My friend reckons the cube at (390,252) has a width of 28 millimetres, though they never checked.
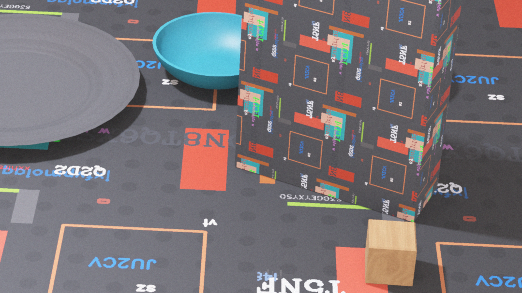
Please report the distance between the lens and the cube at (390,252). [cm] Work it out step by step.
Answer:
Physical size ~ 3.8 cm
Endpoints: (365, 251), (416, 254)
Size in pixels = sqrt((416 - 365)**2 + (254 - 251)**2) = 51 px
Focal length ~ 1580 px
Depth = focal length * physical size / size in pixels = 1580 * 3.8 / 51 = 117.7 cm
